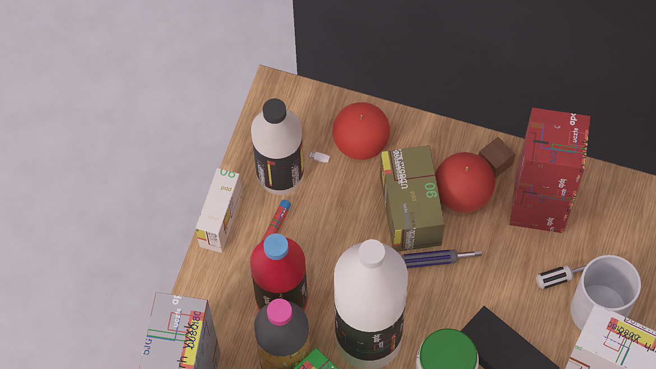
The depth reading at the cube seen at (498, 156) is 7ft.
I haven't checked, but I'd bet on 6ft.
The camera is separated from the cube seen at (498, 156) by 7ft.
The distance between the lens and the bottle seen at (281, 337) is 6ft.
